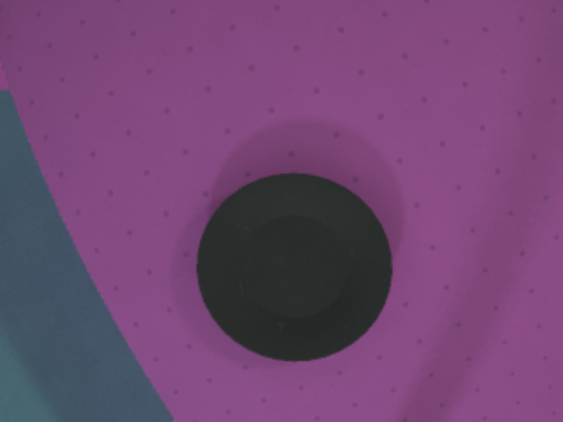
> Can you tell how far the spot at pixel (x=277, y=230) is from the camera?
0.342 metres.
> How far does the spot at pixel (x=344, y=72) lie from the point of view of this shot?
0.325 metres.
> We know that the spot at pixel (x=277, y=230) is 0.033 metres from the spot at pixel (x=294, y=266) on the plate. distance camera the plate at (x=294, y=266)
0.346 metres.
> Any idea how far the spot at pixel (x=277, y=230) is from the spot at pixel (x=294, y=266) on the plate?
0.033 metres.
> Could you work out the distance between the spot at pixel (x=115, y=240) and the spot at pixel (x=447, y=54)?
0.319 metres.
